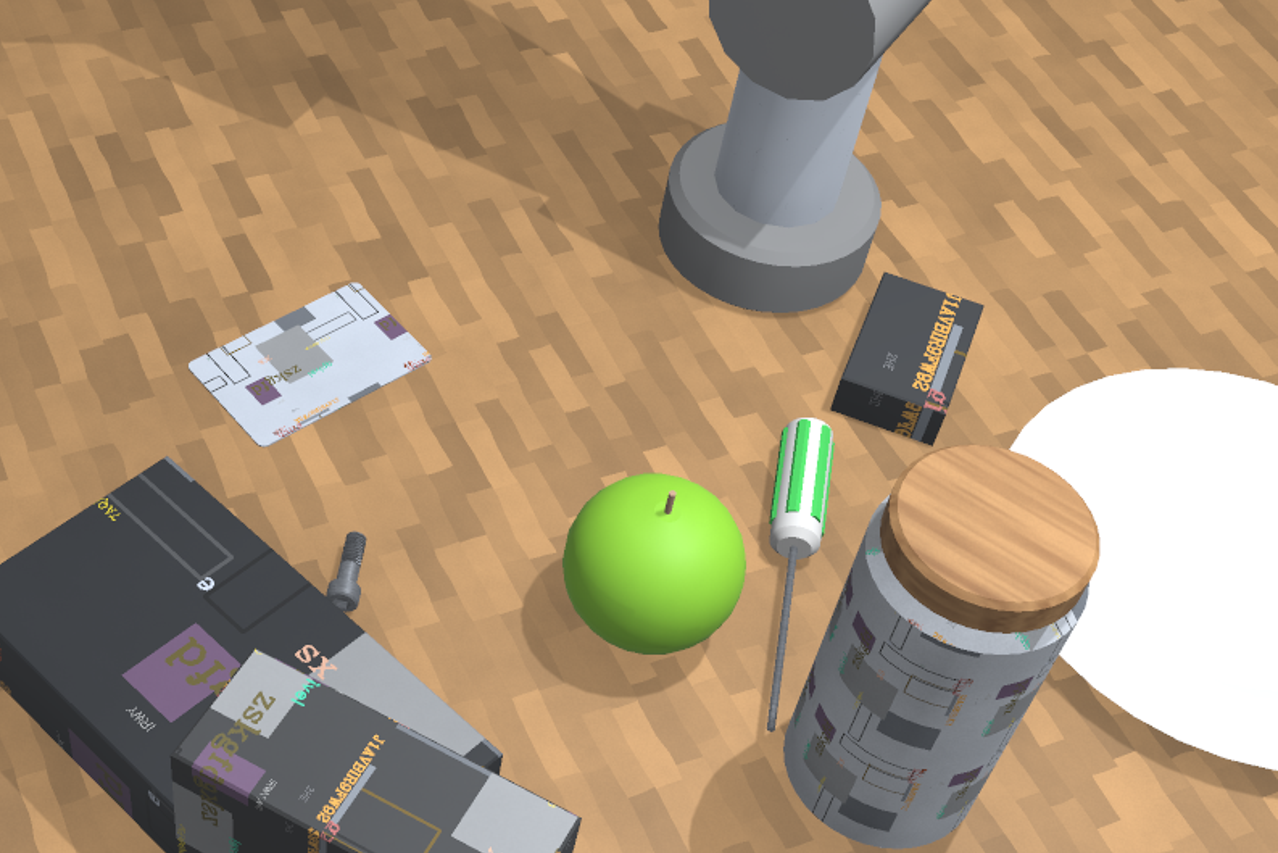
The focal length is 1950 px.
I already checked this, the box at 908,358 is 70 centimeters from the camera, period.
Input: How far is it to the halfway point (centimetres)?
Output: 35 centimeters
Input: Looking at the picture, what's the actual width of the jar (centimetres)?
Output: 5.9 centimeters
